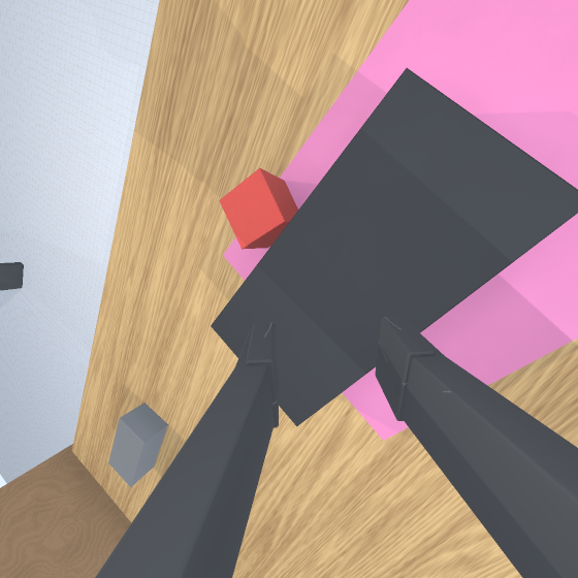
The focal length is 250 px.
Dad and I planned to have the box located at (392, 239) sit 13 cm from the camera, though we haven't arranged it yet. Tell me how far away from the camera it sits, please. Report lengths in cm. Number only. 14.1
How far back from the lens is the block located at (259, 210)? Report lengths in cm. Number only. 18.6
